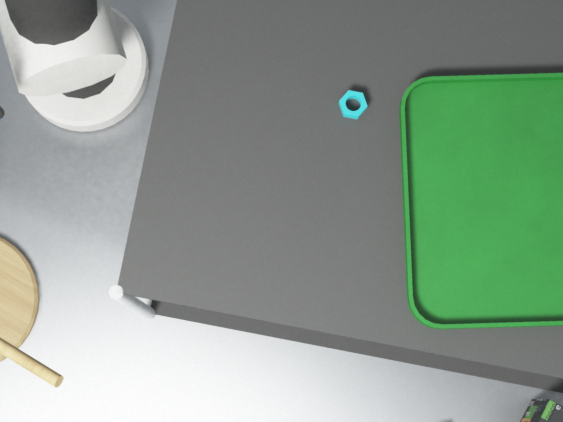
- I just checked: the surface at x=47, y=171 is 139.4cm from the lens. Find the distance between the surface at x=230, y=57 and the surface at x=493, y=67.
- about 22.1cm
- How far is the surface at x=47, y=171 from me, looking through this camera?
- 139.4cm
